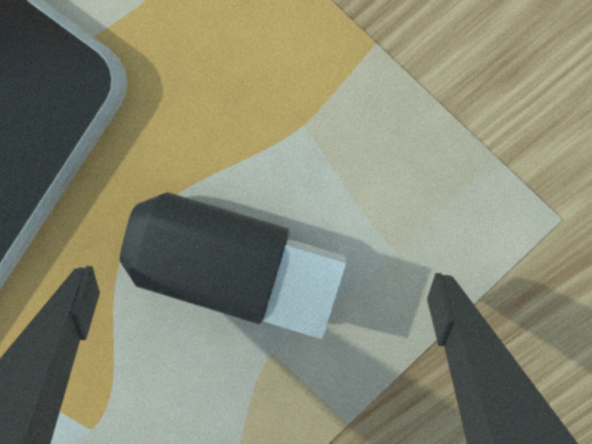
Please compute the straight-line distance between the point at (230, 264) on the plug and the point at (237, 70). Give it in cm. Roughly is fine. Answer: Around 5 cm, point to point.
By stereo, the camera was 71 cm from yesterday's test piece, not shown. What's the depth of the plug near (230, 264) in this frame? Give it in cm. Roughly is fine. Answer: I'd estimate 14 cm.
